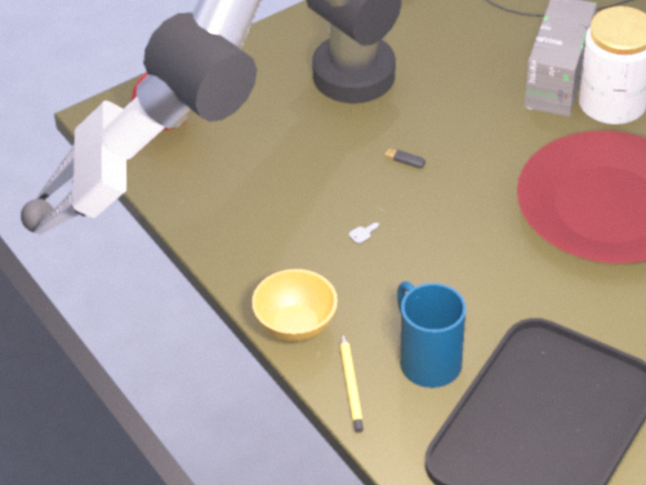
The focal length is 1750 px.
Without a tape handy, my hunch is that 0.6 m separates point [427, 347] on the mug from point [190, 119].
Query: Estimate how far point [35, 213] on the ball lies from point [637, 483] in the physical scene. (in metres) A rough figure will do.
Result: About 0.7 m
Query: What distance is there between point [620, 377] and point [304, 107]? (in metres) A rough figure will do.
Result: About 0.6 m
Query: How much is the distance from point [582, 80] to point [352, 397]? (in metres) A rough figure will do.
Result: About 0.6 m
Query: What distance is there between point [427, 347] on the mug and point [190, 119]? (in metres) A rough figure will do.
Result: About 0.5 m
